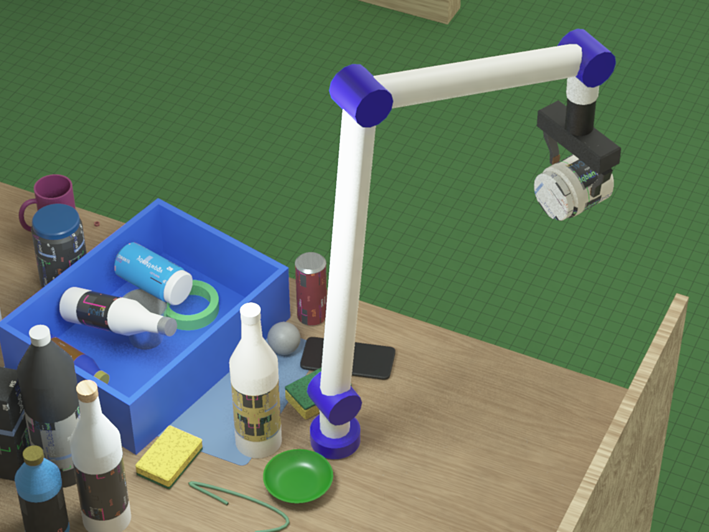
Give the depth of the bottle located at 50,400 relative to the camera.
2.79 m
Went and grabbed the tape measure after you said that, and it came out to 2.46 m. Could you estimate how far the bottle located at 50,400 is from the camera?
2.46 m
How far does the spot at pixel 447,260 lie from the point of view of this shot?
3.9 m
